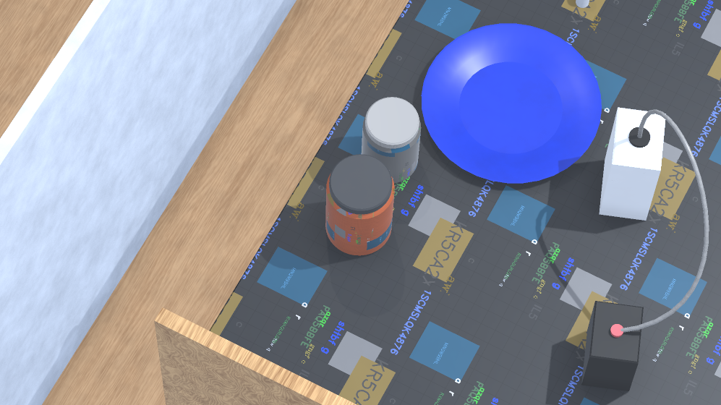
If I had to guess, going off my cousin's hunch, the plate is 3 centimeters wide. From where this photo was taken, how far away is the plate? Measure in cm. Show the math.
True size ≈ 25.0 cm
Edges: (421, 103), (601, 103)
Apparent size = 601 - 421 = 180 px
Focal length ≈ 2480 px
Depth = focal length · true size / apparent size = 2480 · 25.0 / 180 = 344.4 cm
